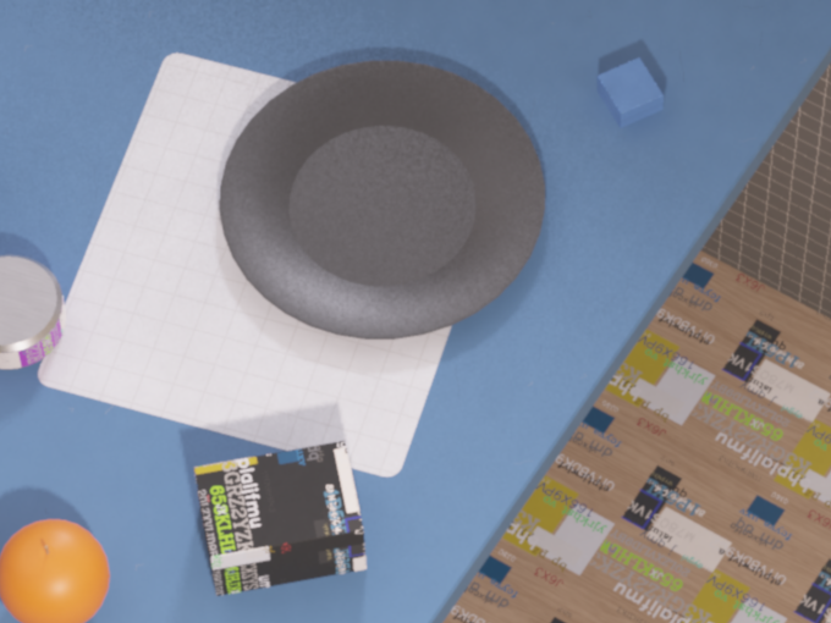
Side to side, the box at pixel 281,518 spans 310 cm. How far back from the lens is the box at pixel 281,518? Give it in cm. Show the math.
310 cm can't be right, so I'll go by the picture.
Actual size ≈ 11.3 cm
Opposite edges: (204, 532), (357, 504)
Size in pixels = √((357 − 204)² + (532 − 504)²) = 156 px
Focal length ≈ 4080 px
Depth = focal length × actual size / size in pixels = 4080 × 11.3 / 156 = 295.5 cm
